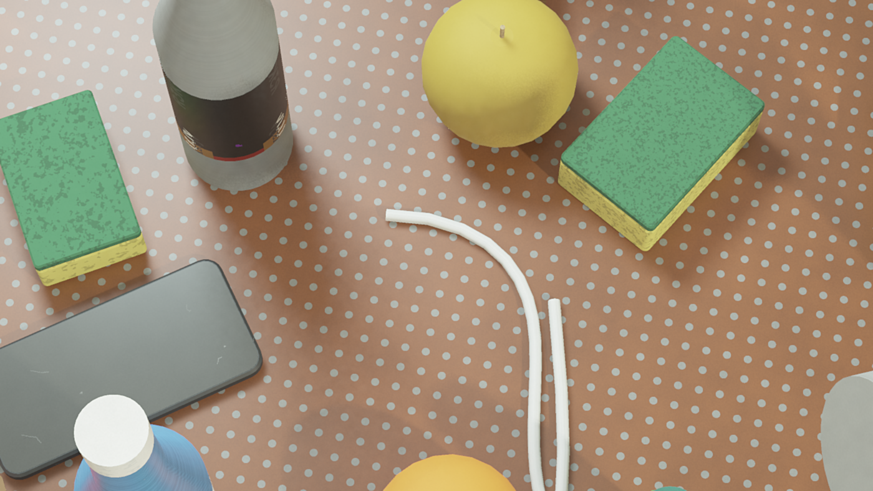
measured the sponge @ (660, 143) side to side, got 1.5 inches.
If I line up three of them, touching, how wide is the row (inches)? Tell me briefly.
That comes to 4.5 inches.
